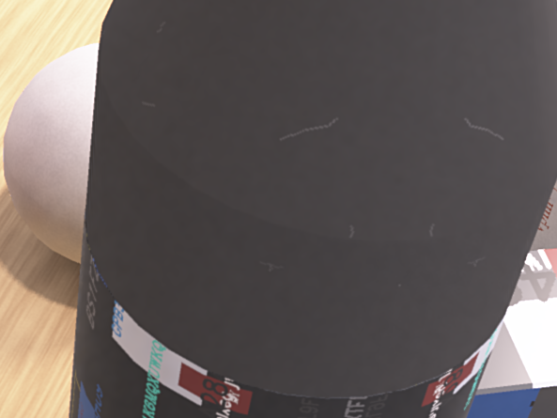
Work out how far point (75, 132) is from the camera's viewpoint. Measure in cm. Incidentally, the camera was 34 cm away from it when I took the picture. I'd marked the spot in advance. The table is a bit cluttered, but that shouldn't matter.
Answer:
34 cm.
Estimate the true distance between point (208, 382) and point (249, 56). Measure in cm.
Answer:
~4.9 cm.
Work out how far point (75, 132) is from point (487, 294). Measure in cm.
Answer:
~16.6 cm.
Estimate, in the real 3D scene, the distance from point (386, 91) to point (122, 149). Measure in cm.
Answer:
~3.7 cm.
